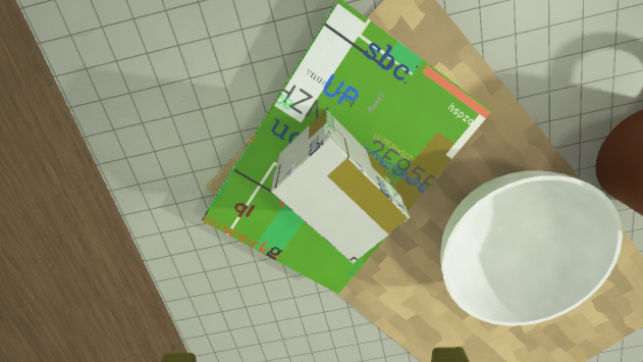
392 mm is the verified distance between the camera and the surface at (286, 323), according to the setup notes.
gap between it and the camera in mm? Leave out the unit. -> 392
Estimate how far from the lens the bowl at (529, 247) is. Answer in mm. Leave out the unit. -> 351
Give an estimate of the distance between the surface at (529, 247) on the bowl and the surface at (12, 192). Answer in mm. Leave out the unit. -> 1214
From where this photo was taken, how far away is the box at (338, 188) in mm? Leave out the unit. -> 237
